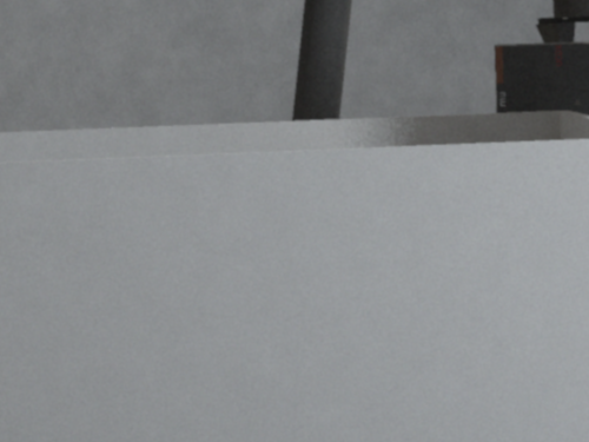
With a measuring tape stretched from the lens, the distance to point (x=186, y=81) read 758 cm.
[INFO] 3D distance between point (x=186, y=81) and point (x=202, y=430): 458 cm.
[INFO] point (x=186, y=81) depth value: 758 cm.
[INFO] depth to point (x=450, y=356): 306 cm.
